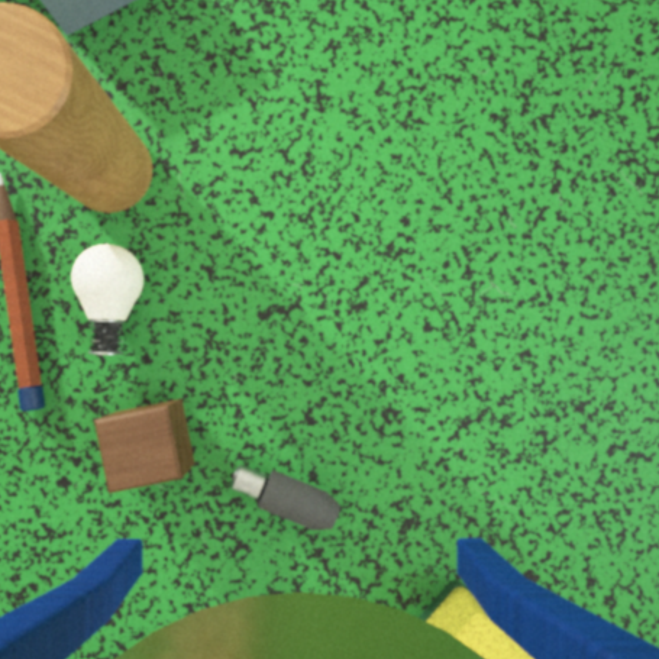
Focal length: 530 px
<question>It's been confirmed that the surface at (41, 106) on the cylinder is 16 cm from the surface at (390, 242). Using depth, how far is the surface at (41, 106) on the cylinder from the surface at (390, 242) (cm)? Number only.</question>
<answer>16</answer>
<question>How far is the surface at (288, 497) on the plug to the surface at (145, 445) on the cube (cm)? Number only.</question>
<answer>6.8</answer>
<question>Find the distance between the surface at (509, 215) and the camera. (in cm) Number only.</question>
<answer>27</answer>
